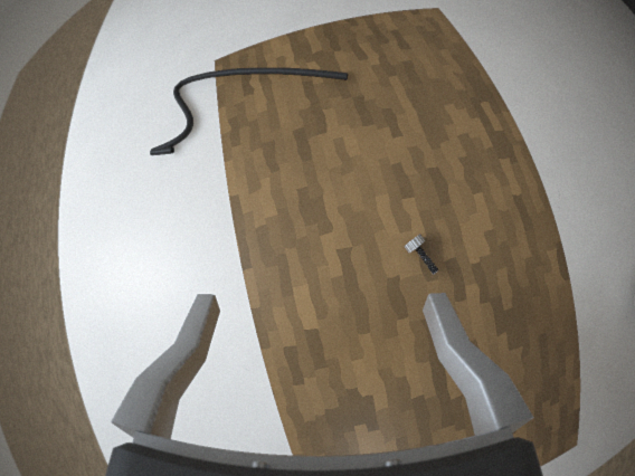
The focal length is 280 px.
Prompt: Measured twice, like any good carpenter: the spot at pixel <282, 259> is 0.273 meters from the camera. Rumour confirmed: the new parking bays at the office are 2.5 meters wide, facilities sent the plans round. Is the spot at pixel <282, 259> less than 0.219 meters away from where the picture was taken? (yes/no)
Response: No.

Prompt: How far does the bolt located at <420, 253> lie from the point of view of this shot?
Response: Approx. 0.243 meters.

